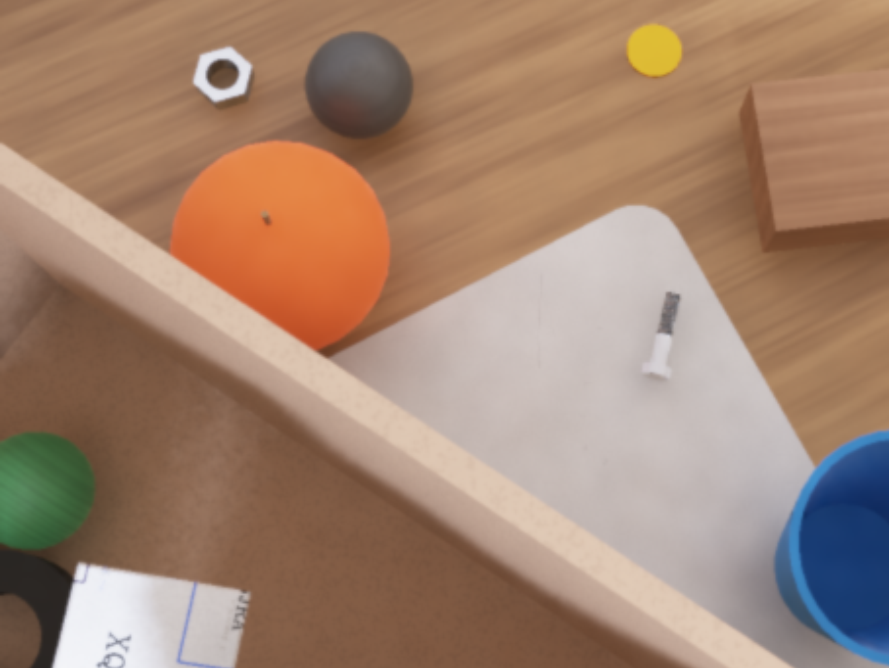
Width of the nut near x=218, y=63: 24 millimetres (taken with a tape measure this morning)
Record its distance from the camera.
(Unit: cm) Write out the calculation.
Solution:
Real size = 2.4 cm (your figure)
Edges: (195, 86), (252, 70)
Size in pixels = √((252 - 195)² + (86 - 70)²) = 59 px
Focal length ≈ 1640 px
Depth = focal length · real size / size in pixels = 1640 · 2.4 / 59 = 66.7 cm
